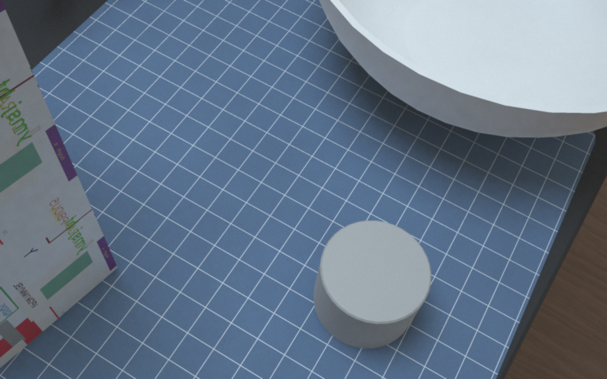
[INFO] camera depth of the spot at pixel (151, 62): 12.7 inches.
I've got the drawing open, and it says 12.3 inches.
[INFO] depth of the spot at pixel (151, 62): 12.3 inches.
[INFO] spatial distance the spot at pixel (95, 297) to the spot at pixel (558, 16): 10.5 inches.
